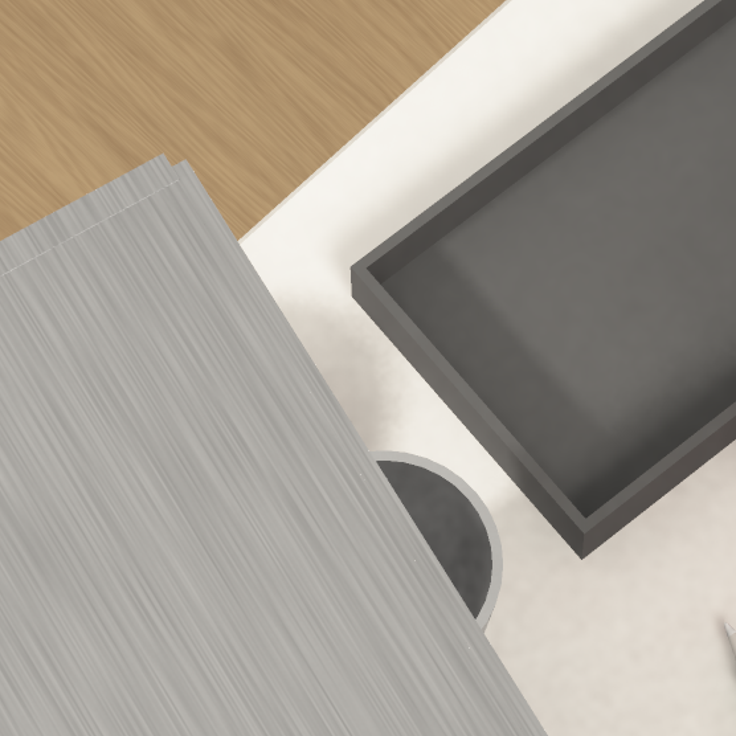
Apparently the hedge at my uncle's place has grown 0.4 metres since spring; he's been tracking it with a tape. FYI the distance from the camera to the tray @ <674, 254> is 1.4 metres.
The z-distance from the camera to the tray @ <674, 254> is 1.4 metres.
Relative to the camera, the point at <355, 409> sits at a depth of 1.39 metres.
